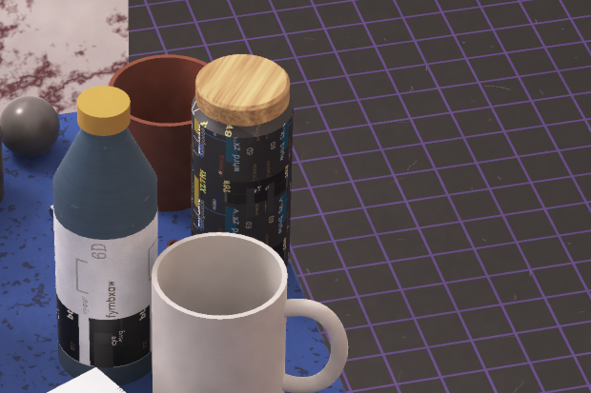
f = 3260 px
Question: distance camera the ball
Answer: Roughly 208 cm.

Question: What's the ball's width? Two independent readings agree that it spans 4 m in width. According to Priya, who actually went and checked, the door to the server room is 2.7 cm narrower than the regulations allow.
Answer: Roughly 4 cm. The 4 m figure must have the wrong number or unit.

